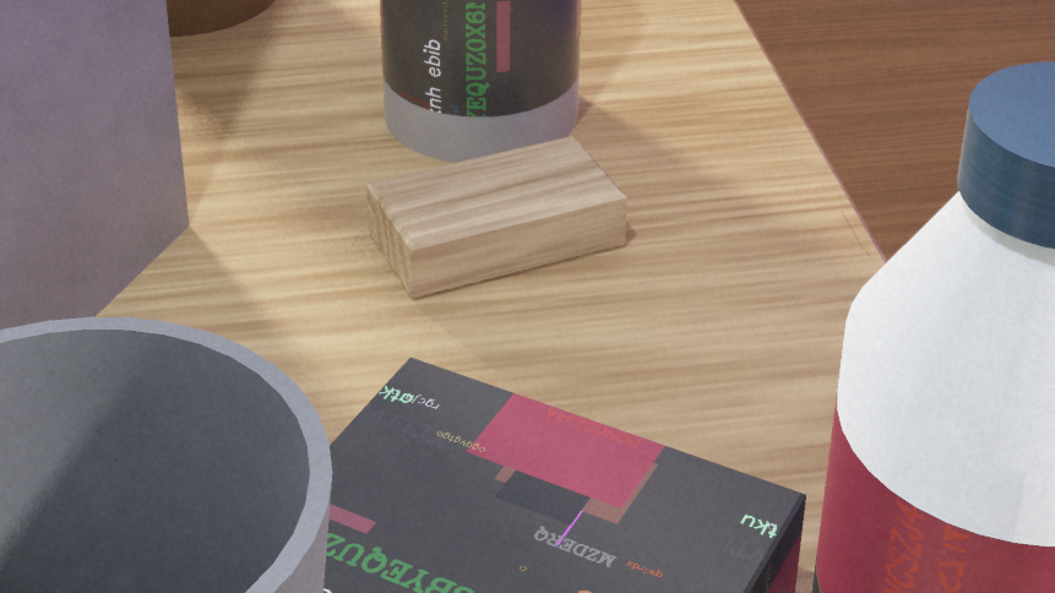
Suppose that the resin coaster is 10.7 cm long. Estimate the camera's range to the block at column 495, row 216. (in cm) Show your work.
Physical size: about 6.1 cm
Edge pixels: (377, 244), (615, 184)
Size in pixels = sqrt((615 - 377)^2 + (244 - 184)^2) = 245 px
Focal length: about 1920 px
Depth = focal length * physical size / size in pixels = 1920 * 6.1 / 245 = 47.8 cm
